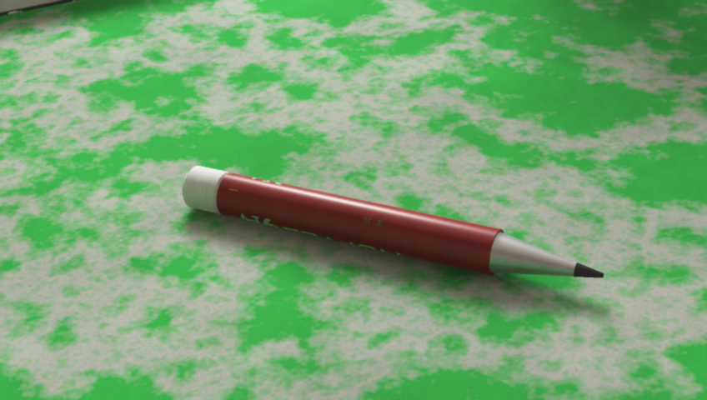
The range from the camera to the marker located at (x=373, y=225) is 12.7 in.
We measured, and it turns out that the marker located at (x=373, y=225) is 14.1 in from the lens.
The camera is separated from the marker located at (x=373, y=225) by 14.1 in.
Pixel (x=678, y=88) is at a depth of 18 in.
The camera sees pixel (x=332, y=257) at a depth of 14.4 in.
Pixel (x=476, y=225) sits 13.8 in from the camera.
